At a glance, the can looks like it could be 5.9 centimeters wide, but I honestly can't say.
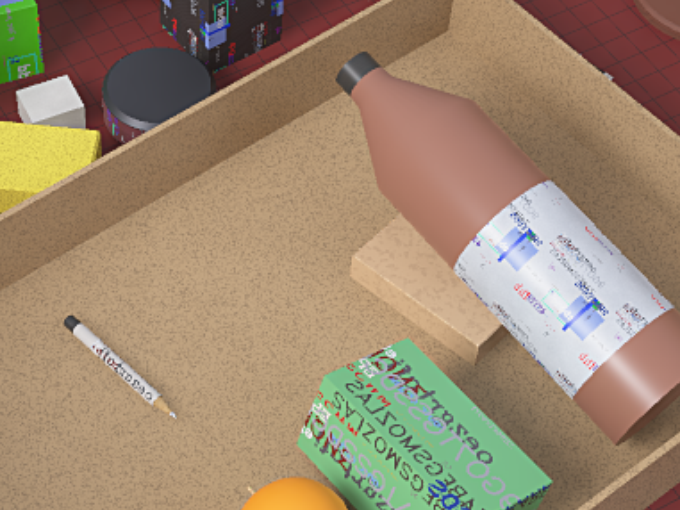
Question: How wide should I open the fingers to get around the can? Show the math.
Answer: Depth ≈ 126.1 cm
Edges: (104, 111), (199, 58)
Size in pixels = √((199 - 104)² + (111 - 58)²) = 109 px
Focal length ≈ 1700 px
True size = depth × size in pixels / focal length = 126.1 × 109 / 1700 = 8.1 cm
